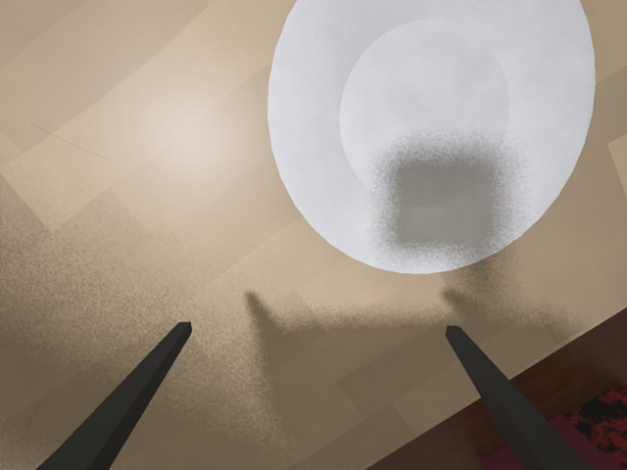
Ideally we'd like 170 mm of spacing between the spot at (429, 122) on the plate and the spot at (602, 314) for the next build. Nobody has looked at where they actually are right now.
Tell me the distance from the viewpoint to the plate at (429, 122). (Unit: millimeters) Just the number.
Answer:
156
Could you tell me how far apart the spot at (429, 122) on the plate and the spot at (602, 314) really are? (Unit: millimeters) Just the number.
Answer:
180
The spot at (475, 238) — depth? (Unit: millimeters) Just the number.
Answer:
163
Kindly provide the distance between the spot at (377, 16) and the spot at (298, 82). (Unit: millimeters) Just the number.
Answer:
49
